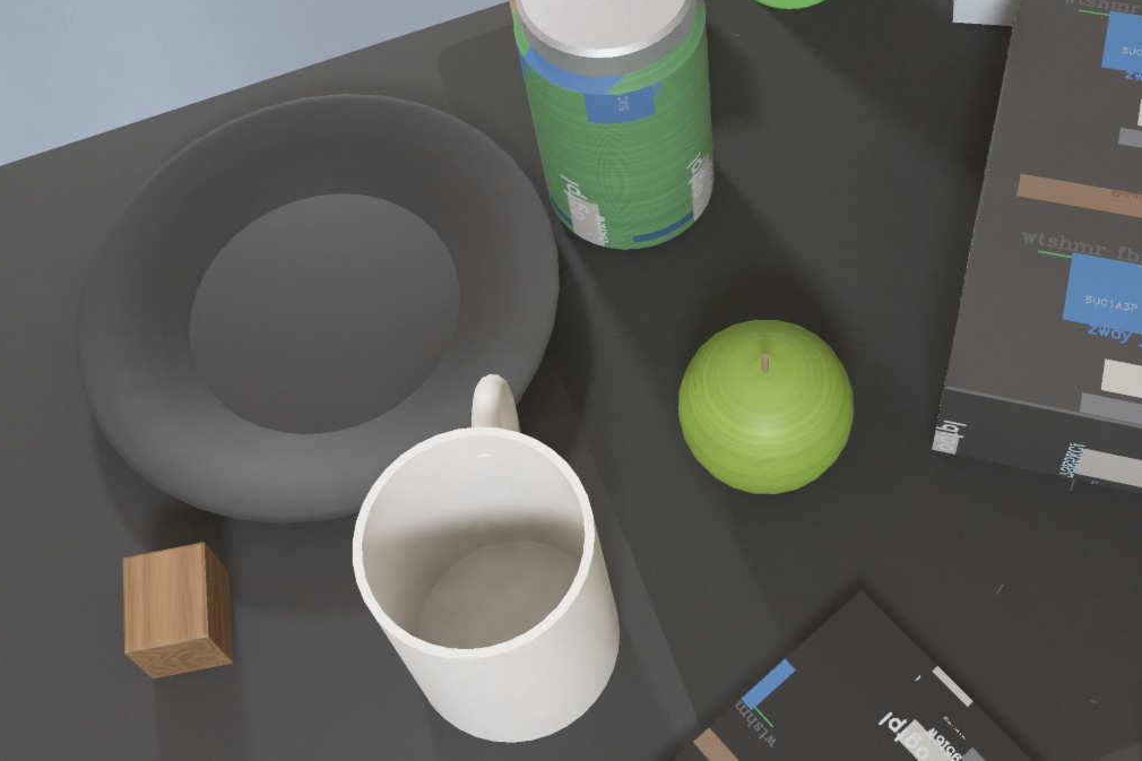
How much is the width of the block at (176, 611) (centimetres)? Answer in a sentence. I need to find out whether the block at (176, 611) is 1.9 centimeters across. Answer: Edge to edge, the block at (176, 611) spans 3.9 centimeters.
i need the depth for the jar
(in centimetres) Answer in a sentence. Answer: The range from the camera to the jar is 58.1 centimeters.
